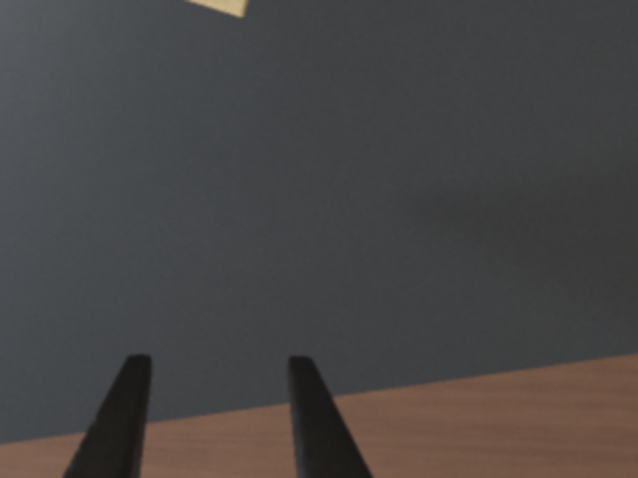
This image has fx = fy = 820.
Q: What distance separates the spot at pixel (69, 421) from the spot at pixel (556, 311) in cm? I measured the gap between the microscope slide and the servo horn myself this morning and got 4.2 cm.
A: 19.2
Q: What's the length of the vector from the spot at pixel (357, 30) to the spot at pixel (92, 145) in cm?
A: 9.5
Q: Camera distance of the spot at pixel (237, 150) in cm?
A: 27.4
